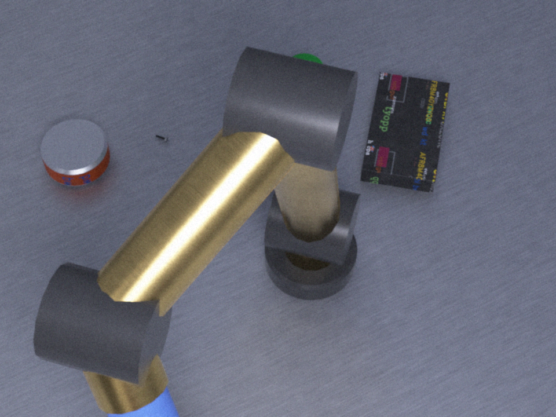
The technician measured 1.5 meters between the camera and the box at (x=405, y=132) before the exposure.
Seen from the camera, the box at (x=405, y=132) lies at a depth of 1.5 meters.
